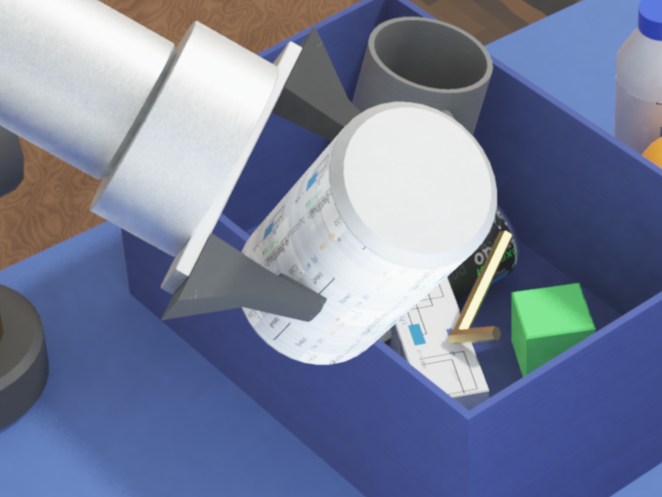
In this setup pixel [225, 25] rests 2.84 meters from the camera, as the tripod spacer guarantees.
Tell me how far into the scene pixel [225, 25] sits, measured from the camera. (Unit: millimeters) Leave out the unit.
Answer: 2840
